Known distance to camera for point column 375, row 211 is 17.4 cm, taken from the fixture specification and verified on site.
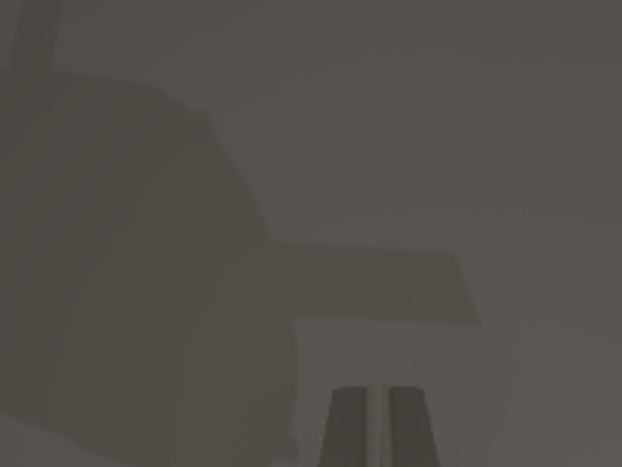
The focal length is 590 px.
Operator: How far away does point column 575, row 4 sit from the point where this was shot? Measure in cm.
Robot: 18.6
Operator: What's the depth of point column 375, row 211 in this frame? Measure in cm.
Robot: 17.4
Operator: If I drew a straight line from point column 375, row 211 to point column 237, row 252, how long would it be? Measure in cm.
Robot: 4.3
